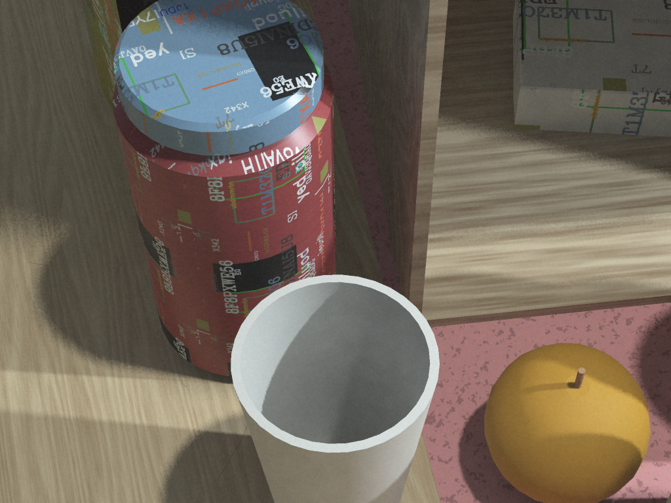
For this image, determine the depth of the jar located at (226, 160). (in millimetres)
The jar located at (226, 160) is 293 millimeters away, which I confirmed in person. 293 millimeters
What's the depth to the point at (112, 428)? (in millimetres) around 362 millimeters
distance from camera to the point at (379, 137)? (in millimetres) around 405 millimeters
